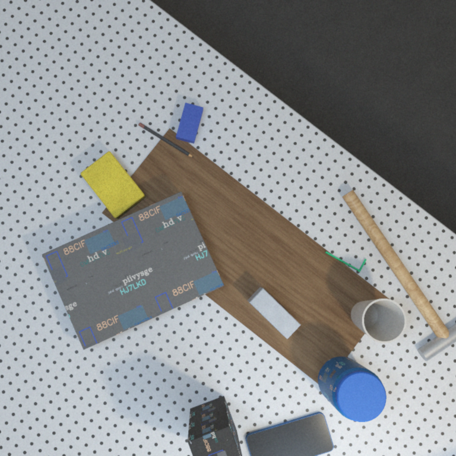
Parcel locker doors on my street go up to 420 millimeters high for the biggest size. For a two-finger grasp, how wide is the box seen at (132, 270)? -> 189 millimeters
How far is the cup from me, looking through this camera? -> 1050 millimeters
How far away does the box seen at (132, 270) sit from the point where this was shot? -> 1024 millimeters
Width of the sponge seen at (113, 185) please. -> 70 millimeters
